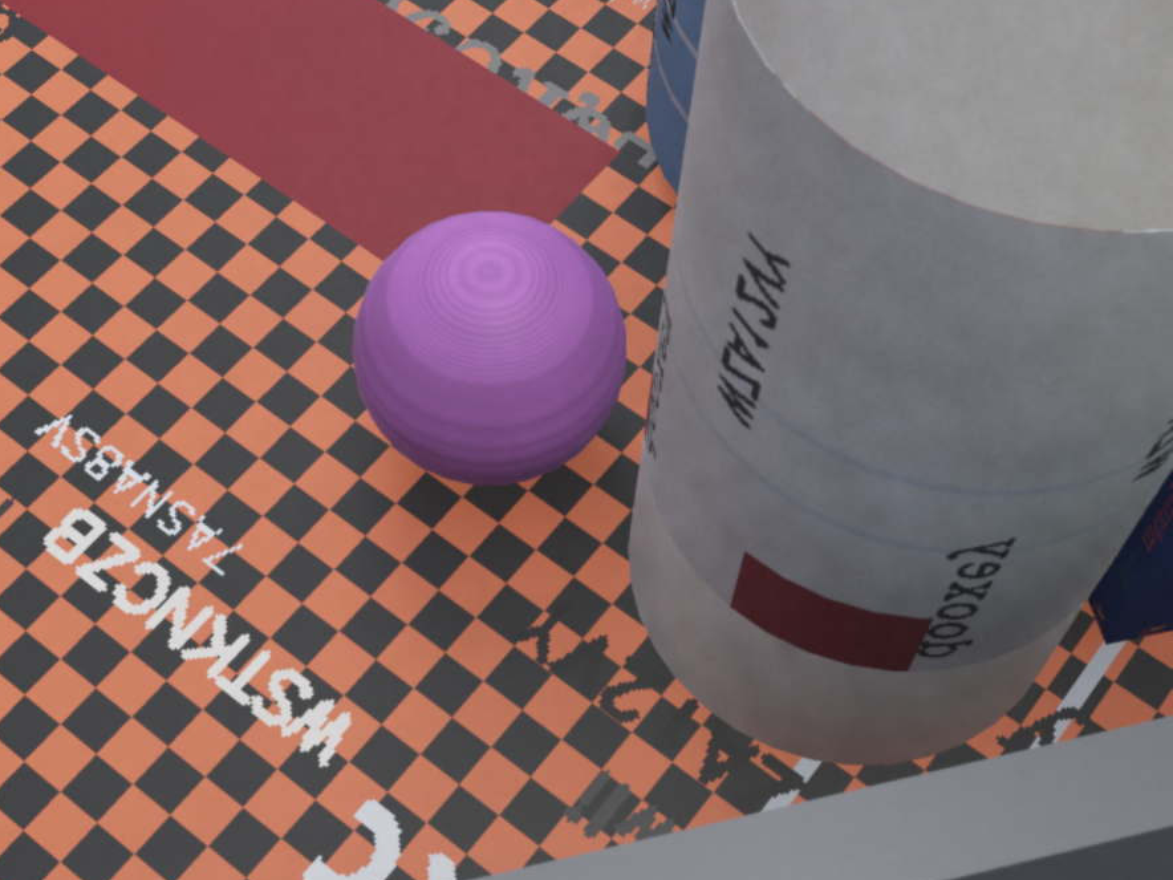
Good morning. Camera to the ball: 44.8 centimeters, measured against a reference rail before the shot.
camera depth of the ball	44.8 centimeters
